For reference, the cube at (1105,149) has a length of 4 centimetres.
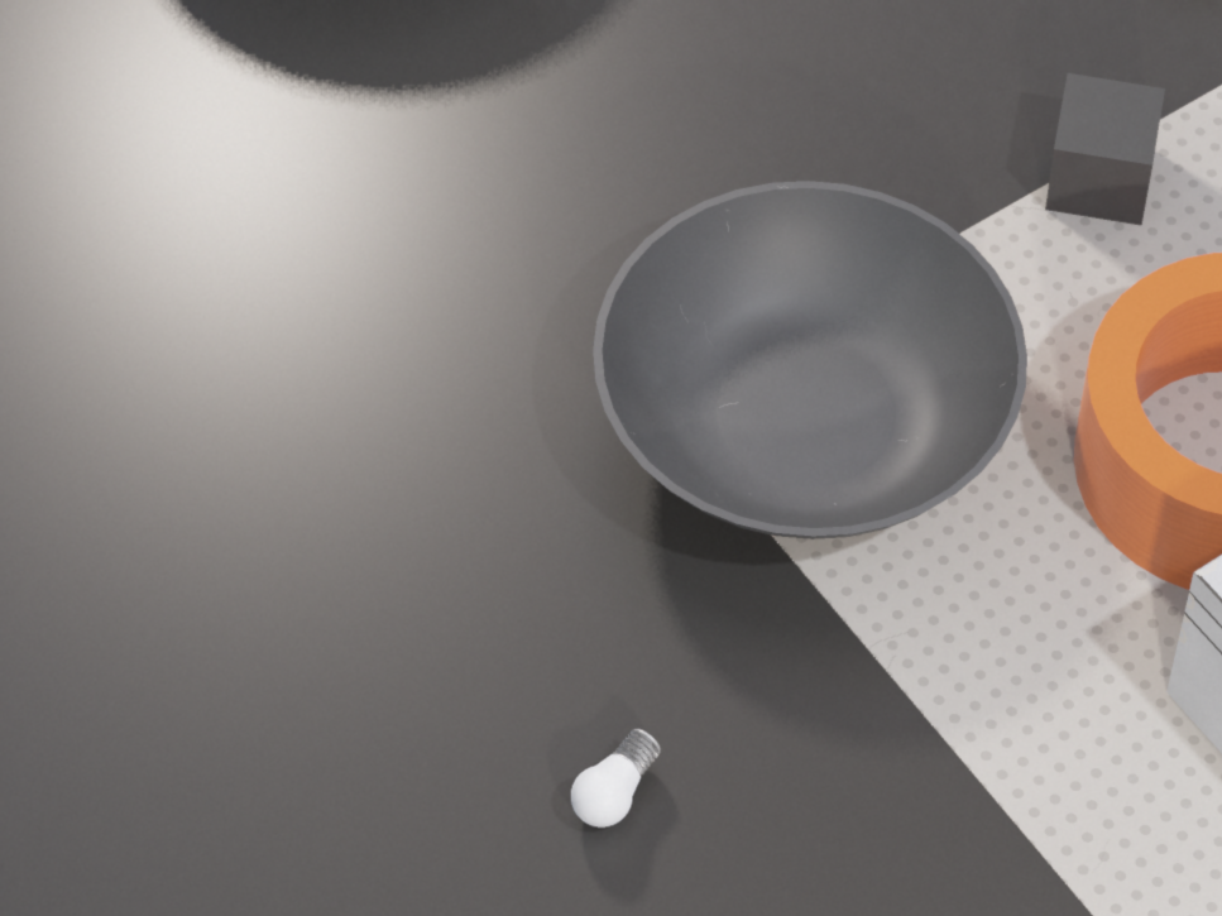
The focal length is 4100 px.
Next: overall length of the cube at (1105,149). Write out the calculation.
True size ≈ 4.0 cm (given)
There's nothing to calculate: the length is 4.0 cm.
